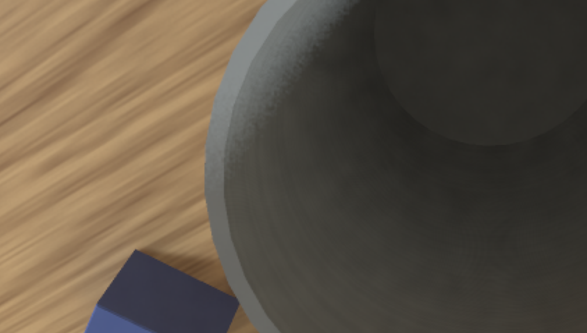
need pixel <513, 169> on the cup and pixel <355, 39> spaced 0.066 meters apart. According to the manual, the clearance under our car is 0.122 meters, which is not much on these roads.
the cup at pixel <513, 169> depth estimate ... 0.242 meters
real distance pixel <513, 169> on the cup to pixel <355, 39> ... 0.049 meters
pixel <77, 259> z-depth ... 0.291 meters
